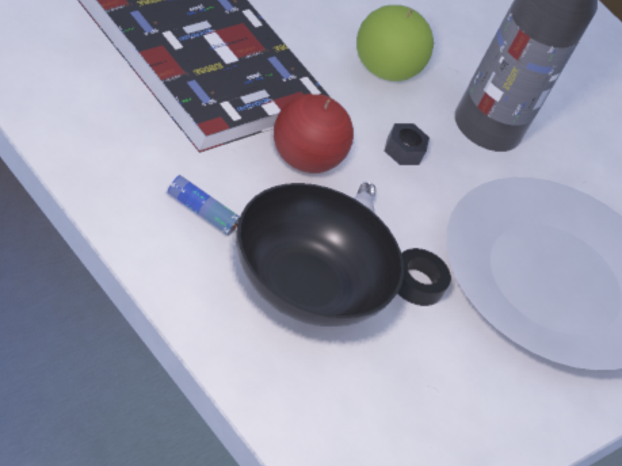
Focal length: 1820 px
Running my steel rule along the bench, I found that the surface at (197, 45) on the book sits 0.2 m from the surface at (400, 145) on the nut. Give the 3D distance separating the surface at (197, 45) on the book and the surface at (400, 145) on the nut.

0.2 m.

